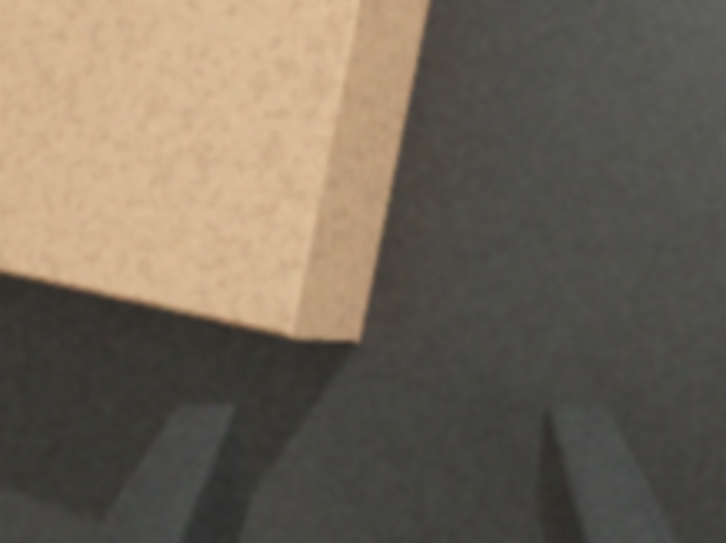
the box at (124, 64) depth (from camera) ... 13 centimetres
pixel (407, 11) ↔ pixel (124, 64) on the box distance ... 5 centimetres
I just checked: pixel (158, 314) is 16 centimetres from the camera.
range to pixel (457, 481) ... 13 centimetres
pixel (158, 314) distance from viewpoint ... 16 centimetres
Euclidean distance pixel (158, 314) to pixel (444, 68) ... 8 centimetres
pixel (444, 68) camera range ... 14 centimetres
